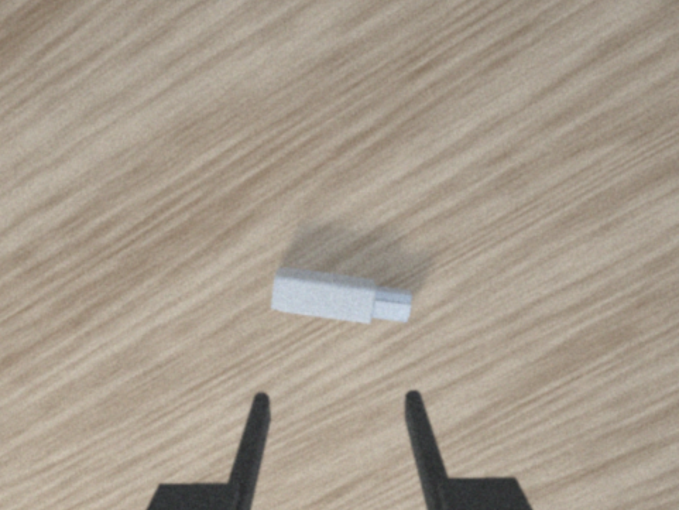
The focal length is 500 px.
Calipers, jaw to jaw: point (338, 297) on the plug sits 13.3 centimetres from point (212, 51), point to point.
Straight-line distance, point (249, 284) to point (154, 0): 14.3 centimetres.
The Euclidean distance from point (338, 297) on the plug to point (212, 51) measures 13.3 centimetres.
